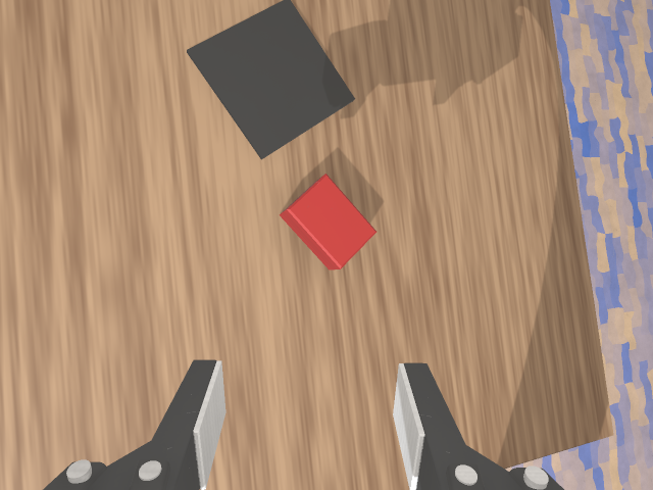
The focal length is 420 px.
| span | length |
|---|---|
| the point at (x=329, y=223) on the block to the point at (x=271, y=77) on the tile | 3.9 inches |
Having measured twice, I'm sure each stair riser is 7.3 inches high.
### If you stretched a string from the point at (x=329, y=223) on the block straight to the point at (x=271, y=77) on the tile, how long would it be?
3.9 inches

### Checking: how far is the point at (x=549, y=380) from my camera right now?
12.2 inches

